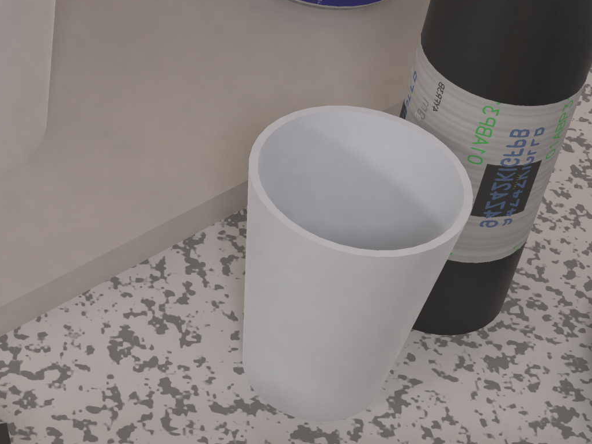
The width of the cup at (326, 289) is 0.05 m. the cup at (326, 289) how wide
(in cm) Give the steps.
Real span ≈ 5.0 cm (your figure)
There's nothing to calculate: the width is 5.0 cm.
